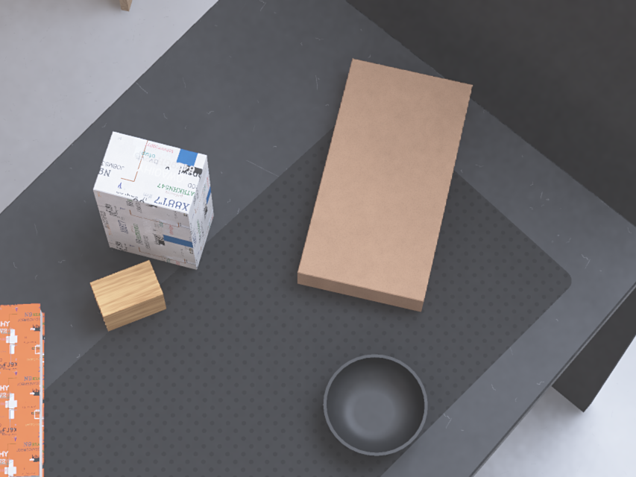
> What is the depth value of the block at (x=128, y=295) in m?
1.67 metres
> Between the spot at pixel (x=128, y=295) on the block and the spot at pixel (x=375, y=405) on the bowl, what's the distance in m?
0.27 metres
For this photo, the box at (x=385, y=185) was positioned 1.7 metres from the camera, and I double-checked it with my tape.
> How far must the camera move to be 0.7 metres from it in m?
1 metre
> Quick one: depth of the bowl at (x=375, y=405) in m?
1.65 metres
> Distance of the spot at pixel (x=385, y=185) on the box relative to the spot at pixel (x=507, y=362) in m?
0.22 metres
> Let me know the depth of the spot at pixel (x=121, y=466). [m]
1.63 metres
